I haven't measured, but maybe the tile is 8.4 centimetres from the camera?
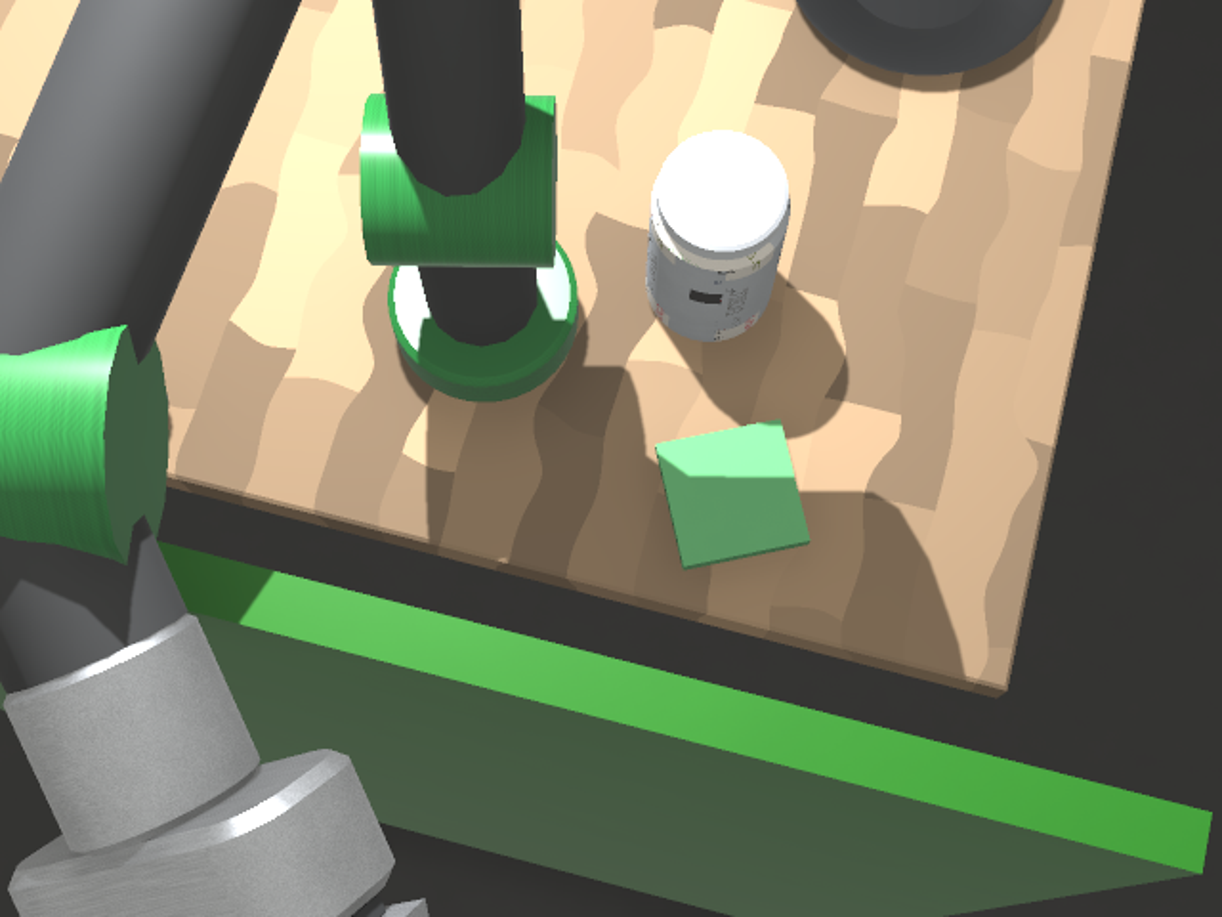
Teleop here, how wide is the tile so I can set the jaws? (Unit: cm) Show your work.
Depth ≈ 95.2 cm
Endpoints: (669, 507), (794, 481)
Apparent size = √((794 − 669)² + (507 − 481)²) = 128 px
Focal length ≈ 1810 px
Physical size = depth × apparent size / focal length = 95.2 × 128 / 1810 = 6.7 cm
